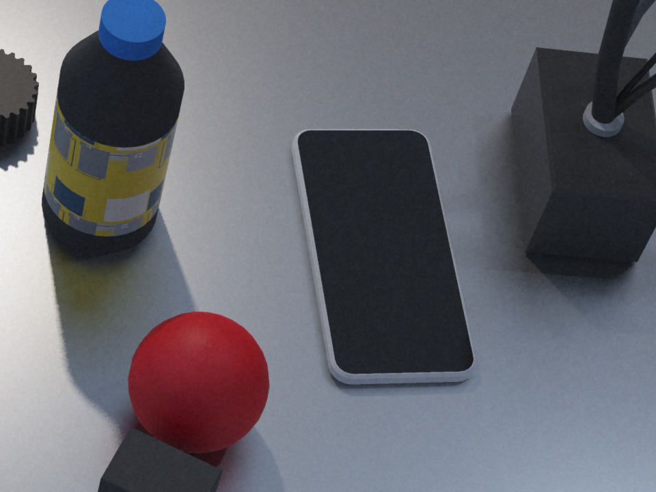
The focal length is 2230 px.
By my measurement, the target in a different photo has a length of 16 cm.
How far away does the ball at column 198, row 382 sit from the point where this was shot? ~101.8 cm
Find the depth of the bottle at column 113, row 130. ~104.4 cm
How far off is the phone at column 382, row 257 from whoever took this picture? ~114.6 cm
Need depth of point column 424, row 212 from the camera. ~116.8 cm
